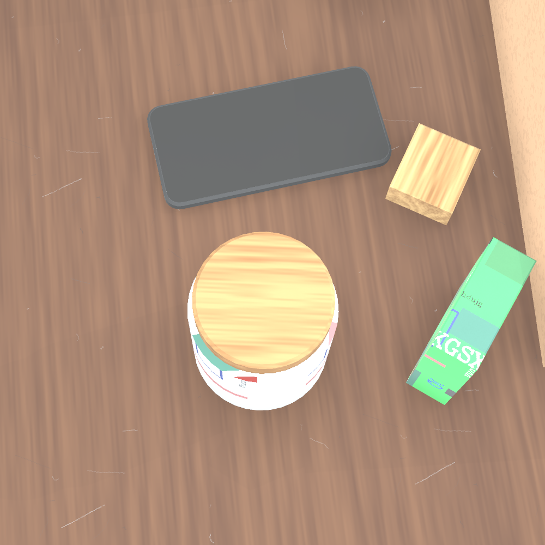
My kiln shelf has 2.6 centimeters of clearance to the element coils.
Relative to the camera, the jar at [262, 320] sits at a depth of 53 centimeters.
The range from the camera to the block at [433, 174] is 65 centimeters.
